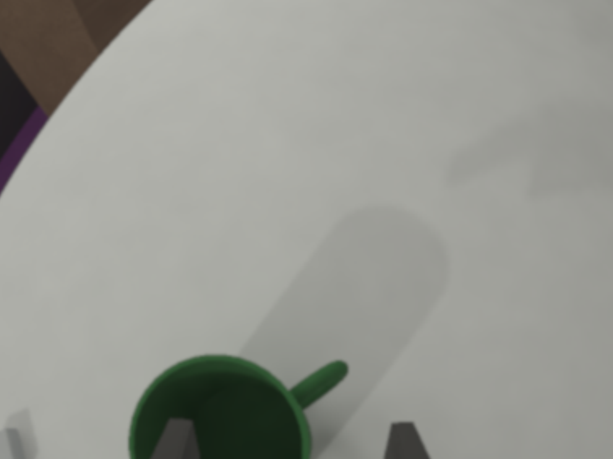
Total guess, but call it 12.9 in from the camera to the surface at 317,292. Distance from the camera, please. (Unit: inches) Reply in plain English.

It's roughly 11.9 in from the lens.

